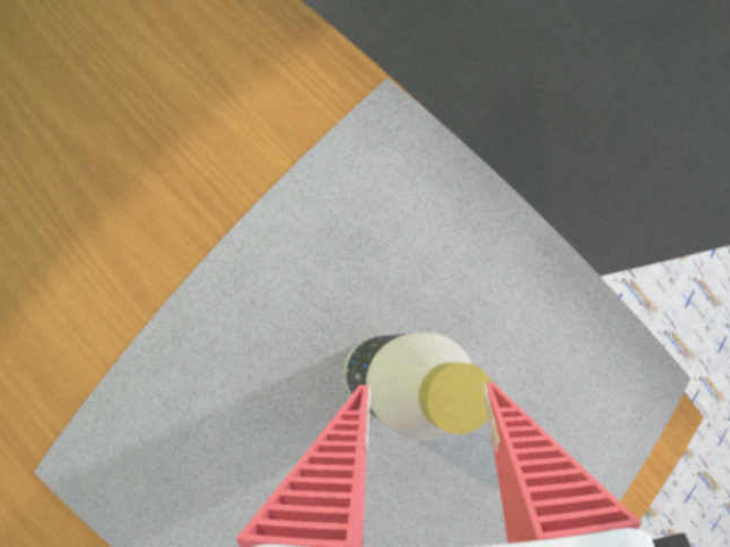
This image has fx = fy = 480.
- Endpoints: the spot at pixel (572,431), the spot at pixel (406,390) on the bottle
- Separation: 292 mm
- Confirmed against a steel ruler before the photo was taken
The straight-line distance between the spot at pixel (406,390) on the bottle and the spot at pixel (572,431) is 292 mm.
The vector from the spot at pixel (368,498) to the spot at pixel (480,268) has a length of 244 mm.
